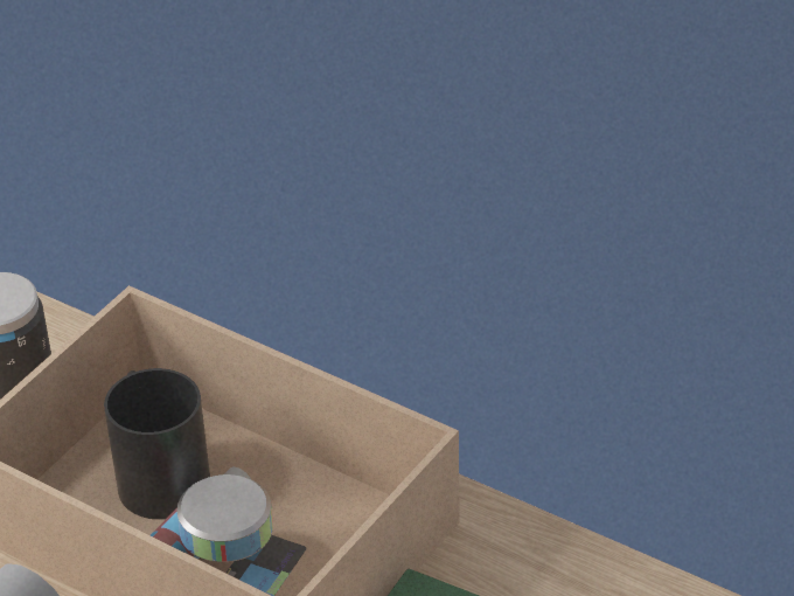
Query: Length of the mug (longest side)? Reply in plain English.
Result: 0.14 m.
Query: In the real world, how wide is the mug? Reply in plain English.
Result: I'd say 0.09 m.
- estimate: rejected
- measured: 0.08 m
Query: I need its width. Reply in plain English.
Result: The answer is 0.08 m.
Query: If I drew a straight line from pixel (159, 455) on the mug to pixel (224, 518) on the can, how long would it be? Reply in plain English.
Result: It comes to 0.1 m.
